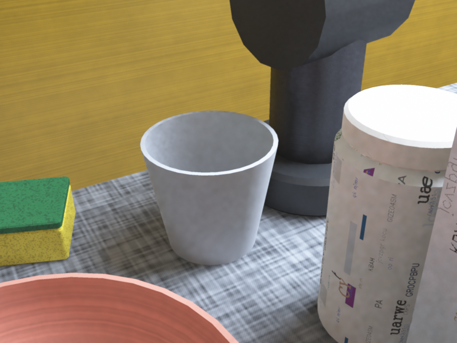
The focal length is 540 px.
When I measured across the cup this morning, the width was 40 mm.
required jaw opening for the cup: 40 mm.
